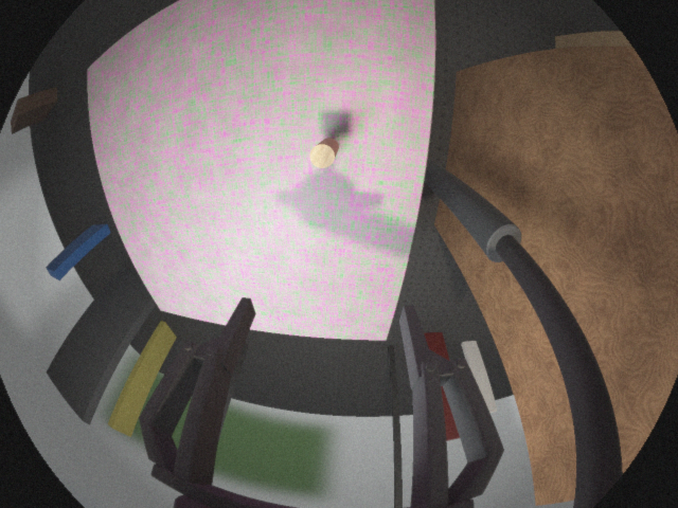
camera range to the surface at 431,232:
1.199 meters.
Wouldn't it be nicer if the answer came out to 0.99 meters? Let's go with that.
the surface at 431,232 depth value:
1.199 meters.
